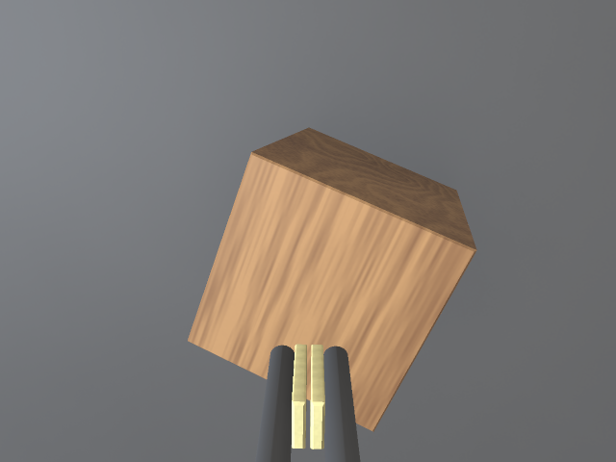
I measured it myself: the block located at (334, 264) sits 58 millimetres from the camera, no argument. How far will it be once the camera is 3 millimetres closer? 55 millimetres
